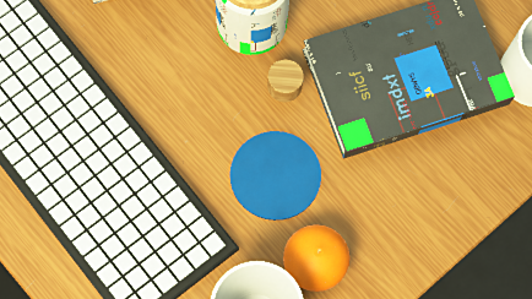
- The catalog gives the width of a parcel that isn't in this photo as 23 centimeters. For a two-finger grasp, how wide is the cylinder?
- 3.4 centimeters
